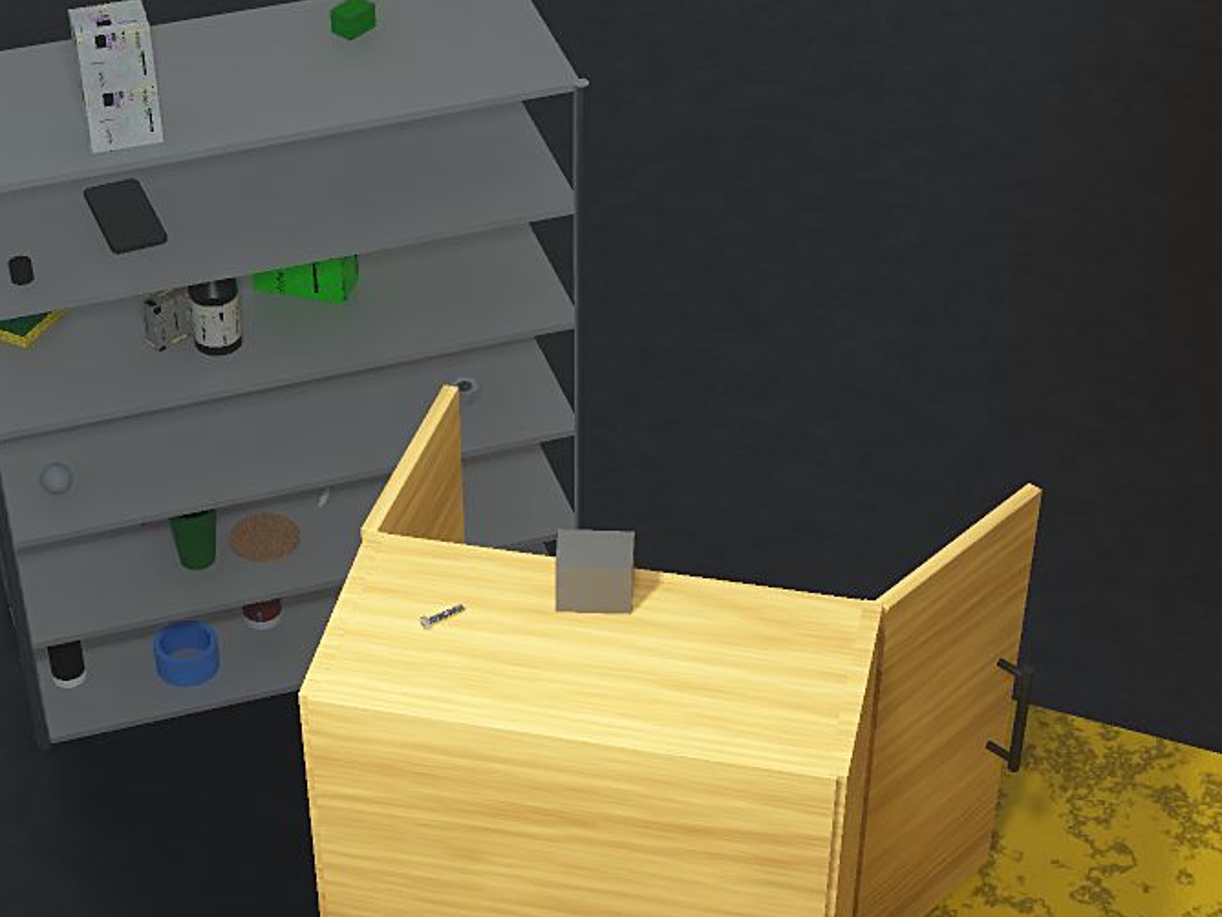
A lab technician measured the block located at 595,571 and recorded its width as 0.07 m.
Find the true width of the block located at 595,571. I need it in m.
0.07
